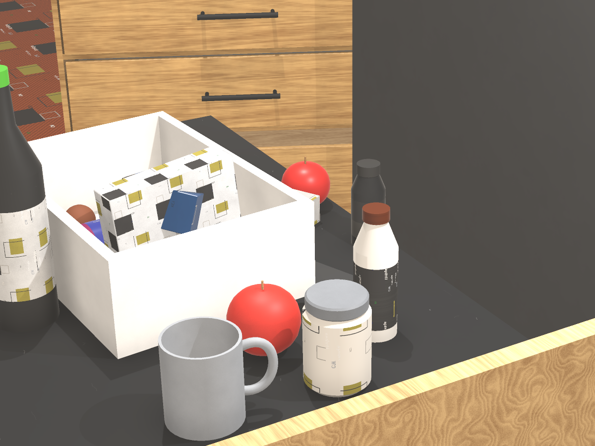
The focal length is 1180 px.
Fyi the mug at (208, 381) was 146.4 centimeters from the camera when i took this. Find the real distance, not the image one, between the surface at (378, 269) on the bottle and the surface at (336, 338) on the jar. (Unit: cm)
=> 16.2 centimeters
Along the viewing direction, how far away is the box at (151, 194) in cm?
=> 174.5 centimeters
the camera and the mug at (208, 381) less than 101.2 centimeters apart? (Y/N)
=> N
